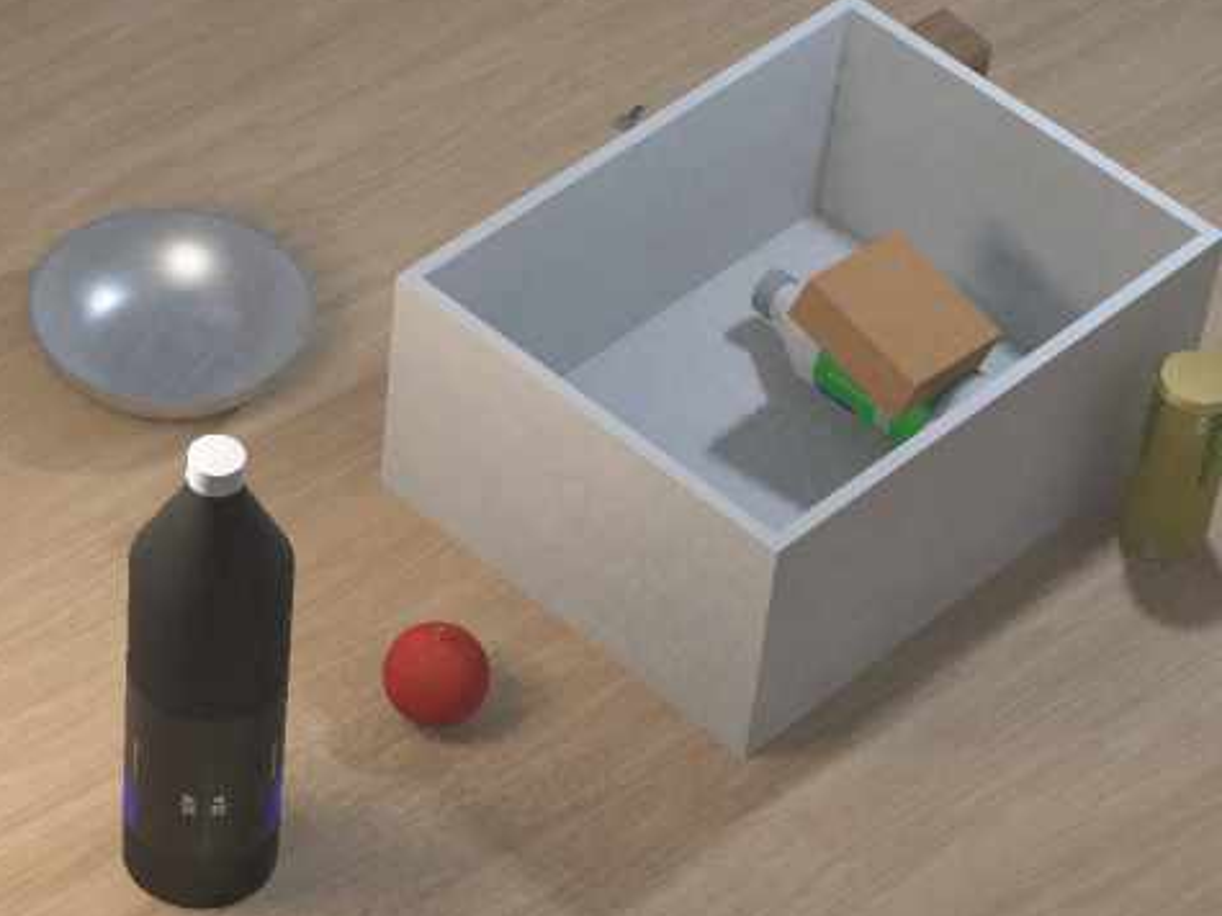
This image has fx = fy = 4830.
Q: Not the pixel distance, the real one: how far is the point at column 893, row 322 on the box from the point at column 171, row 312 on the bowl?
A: 0.46 m
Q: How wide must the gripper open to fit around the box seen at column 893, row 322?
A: 0.1 m
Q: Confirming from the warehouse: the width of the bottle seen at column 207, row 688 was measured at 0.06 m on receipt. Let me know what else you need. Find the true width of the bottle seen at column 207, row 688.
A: 0.06 m
